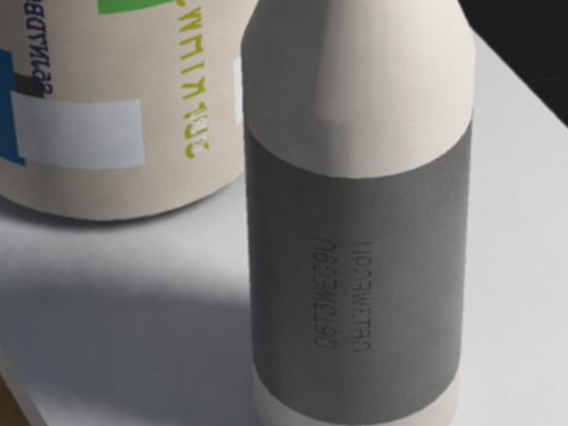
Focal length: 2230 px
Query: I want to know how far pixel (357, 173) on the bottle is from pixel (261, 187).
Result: Measured in 3D, the distance from pixel (357, 173) on the bottle to pixel (261, 187) is 27 mm.
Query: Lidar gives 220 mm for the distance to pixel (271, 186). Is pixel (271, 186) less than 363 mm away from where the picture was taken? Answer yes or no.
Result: yes
